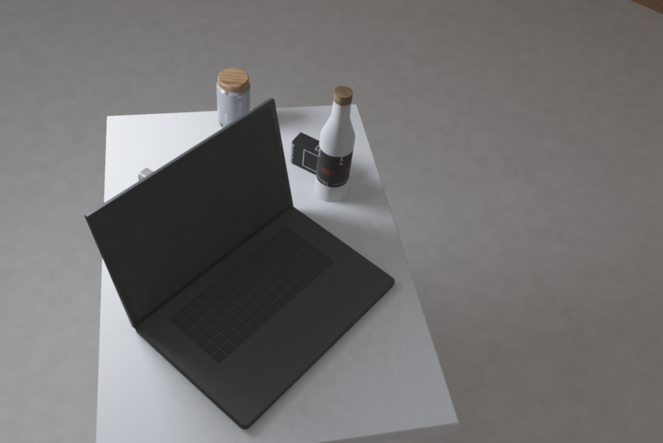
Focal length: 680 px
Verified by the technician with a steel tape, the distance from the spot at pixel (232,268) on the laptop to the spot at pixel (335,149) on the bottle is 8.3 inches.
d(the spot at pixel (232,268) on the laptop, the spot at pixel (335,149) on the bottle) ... 8.3 inches
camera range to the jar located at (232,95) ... 40.5 inches
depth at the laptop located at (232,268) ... 35.4 inches
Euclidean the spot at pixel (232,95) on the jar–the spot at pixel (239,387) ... 17.8 inches
